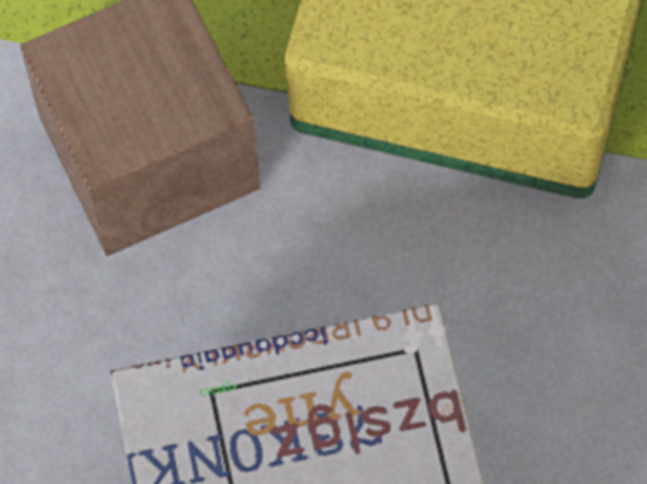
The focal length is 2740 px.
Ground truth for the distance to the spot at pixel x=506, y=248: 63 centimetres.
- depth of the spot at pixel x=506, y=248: 63 centimetres
